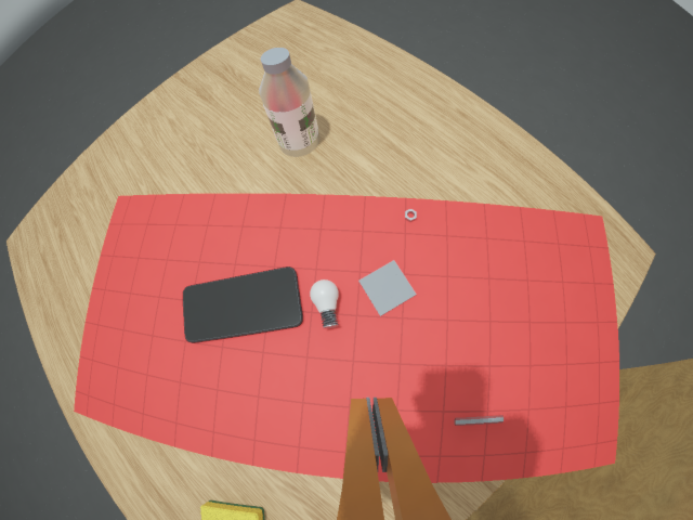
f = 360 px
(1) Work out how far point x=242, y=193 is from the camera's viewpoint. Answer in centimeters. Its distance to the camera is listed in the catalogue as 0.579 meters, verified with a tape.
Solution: 57.9 cm
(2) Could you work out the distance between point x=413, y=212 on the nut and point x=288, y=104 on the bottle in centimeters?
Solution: About 24.8 cm
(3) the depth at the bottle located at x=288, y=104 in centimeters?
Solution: About 47.2 cm
